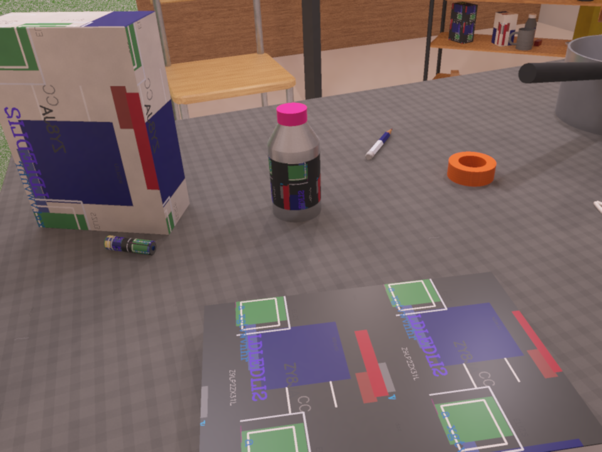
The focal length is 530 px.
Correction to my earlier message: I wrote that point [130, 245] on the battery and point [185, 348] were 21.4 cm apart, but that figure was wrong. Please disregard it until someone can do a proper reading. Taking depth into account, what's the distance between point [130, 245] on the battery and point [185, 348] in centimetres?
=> About 15 cm.
